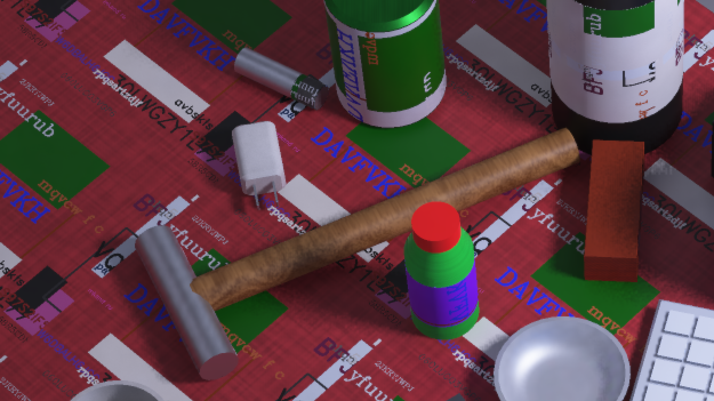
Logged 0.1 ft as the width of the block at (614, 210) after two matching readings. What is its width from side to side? 0.1 ft
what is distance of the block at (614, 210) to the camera about 5.8 ft
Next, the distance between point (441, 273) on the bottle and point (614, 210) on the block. about 0.4 ft
